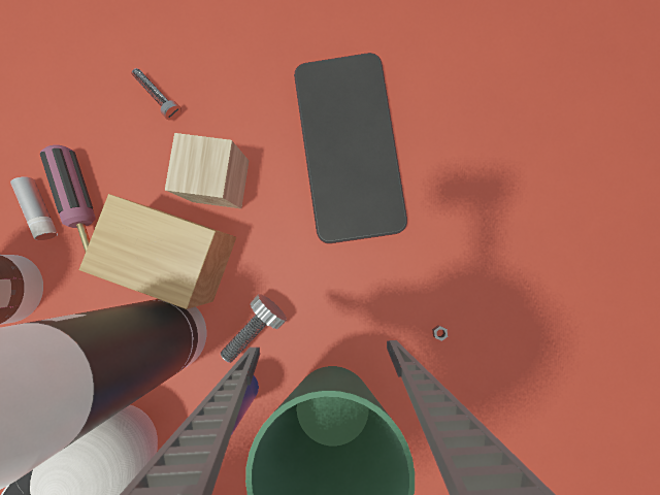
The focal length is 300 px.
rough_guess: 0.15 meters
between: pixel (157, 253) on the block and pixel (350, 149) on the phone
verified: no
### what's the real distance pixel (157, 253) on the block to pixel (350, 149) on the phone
Roughly 0.158 meters.

